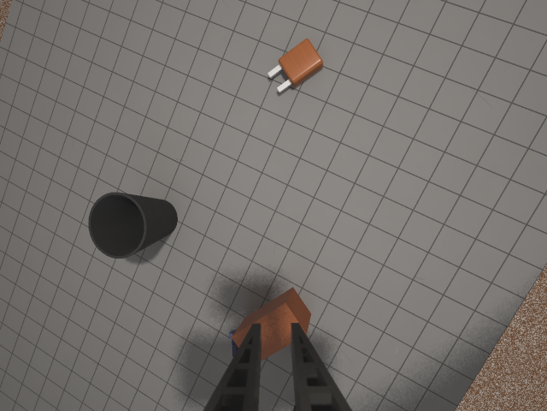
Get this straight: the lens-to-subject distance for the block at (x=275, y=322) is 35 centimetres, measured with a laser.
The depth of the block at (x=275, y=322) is 35 centimetres.
